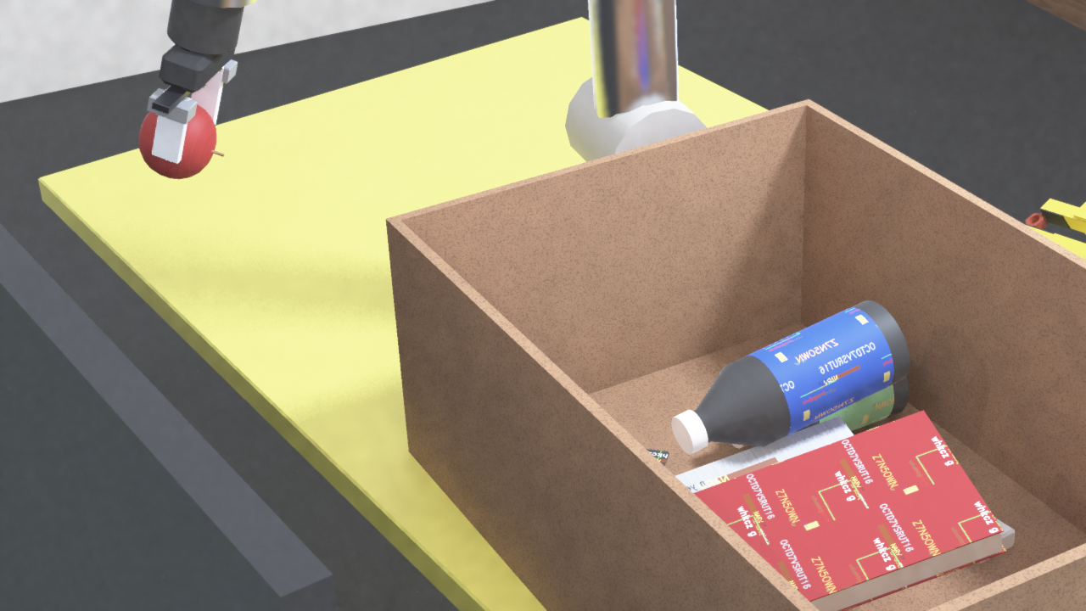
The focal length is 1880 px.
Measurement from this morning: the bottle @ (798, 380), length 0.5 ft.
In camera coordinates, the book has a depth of 3.4 ft.
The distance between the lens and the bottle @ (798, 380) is 3.7 ft.
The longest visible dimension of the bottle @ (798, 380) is 0.5 ft.
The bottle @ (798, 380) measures 0.2 ft across.
